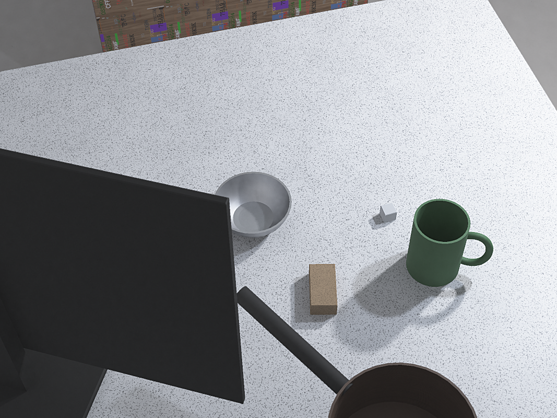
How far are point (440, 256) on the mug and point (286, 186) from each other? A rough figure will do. 25 centimeters
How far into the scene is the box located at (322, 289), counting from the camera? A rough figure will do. 122 centimeters
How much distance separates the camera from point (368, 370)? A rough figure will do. 107 centimeters
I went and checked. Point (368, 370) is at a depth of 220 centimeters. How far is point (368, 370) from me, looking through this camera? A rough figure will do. 220 centimeters
